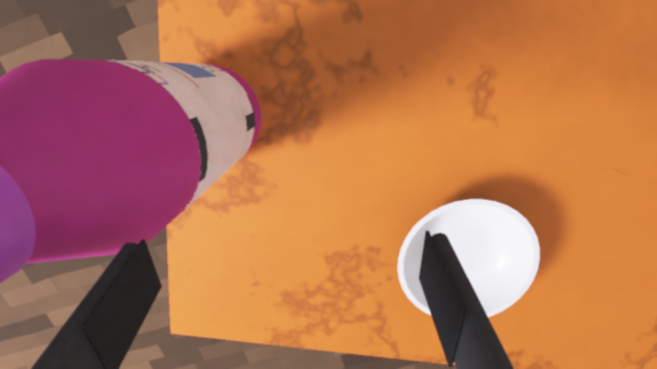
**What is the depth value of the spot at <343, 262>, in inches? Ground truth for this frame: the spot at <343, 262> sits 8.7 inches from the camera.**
8.7 inches

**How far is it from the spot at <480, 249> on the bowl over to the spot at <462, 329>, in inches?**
about 6.4 inches

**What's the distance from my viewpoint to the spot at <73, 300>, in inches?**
about 9.3 inches

